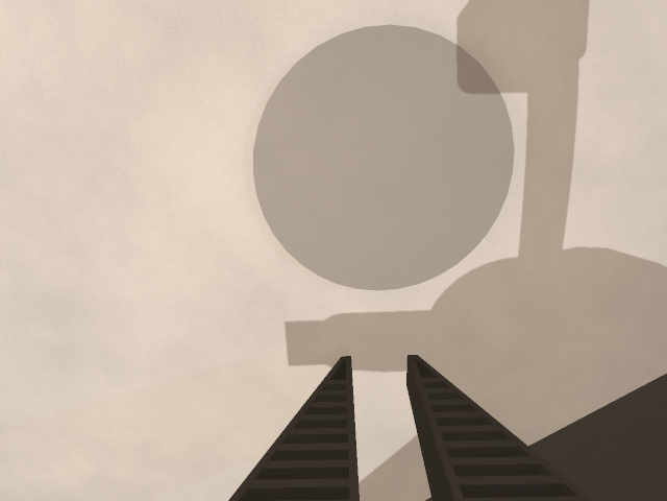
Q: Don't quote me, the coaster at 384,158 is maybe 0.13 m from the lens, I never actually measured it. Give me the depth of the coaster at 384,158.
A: 0.144 m or so.
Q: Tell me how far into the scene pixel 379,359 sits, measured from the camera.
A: It's roughly 0.178 m from the lens.
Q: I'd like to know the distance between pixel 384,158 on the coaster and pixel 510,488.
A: Somewhere around 0.107 m.
